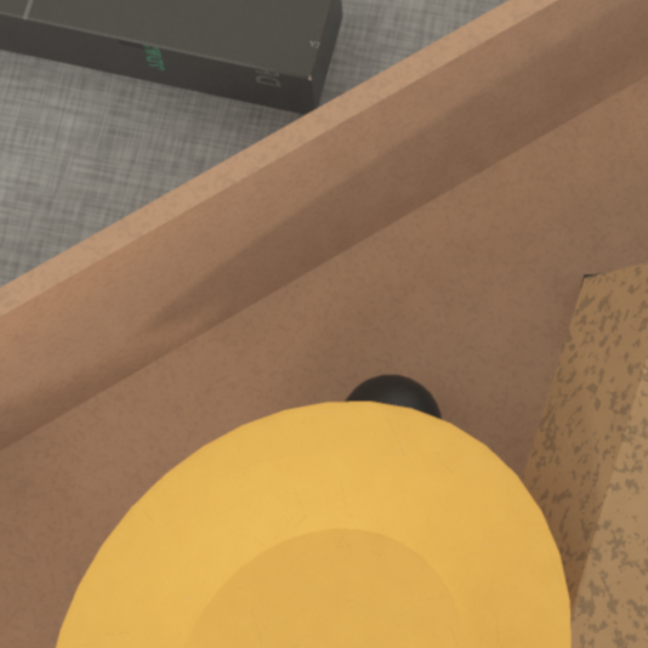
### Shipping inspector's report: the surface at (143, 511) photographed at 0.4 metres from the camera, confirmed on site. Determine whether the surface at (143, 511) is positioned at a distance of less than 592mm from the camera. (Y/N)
Y

